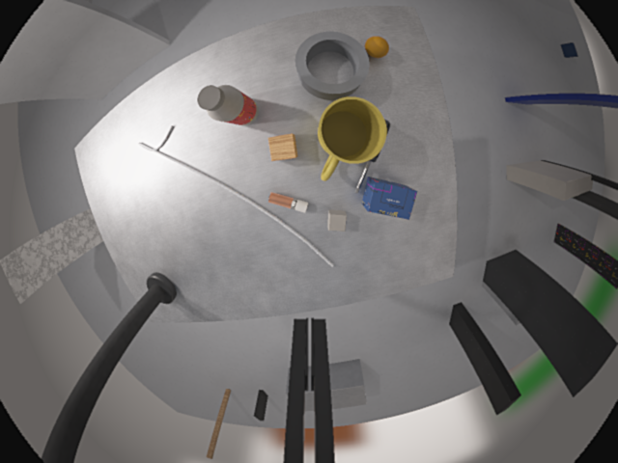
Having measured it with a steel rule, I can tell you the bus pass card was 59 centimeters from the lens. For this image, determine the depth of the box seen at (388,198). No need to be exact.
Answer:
32 centimeters.
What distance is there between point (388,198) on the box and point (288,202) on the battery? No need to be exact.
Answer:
16 centimeters.
